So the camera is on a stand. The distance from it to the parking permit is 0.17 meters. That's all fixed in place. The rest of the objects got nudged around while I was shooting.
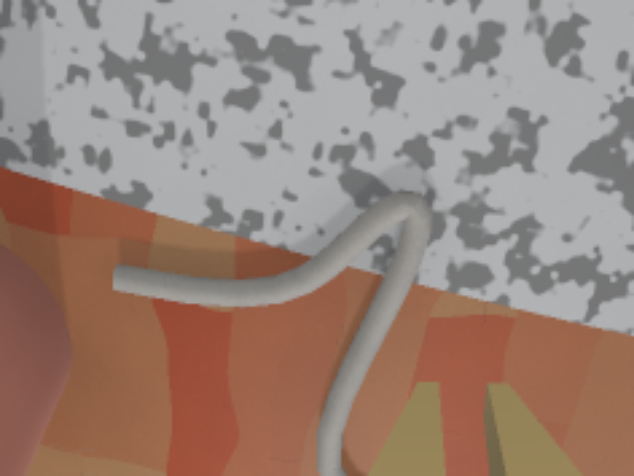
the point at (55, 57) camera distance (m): 0.17
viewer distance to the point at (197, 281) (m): 0.18
